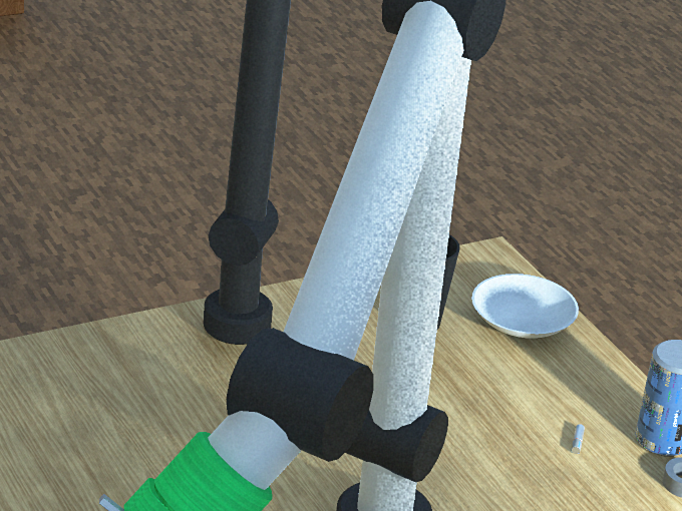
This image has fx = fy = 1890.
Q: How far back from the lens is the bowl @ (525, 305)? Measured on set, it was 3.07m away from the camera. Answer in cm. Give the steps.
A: Depth ≈ 307.0 cm (given)
Answer: 307.0 cm
